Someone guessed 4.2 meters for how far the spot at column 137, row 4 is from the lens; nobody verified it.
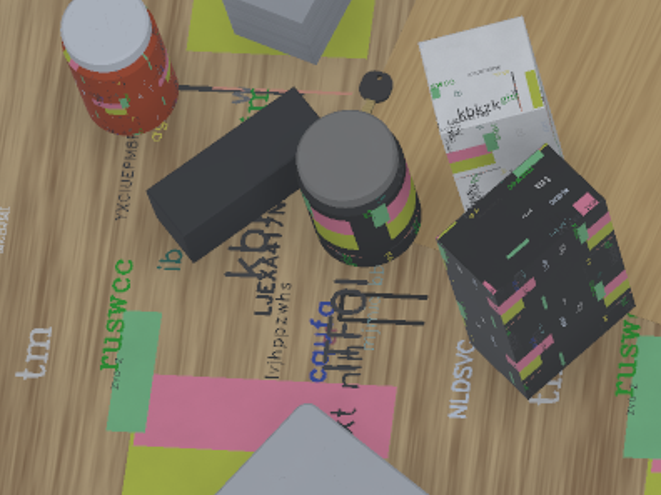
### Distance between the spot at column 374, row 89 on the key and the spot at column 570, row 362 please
0.25 meters

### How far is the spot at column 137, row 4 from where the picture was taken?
5.4 meters

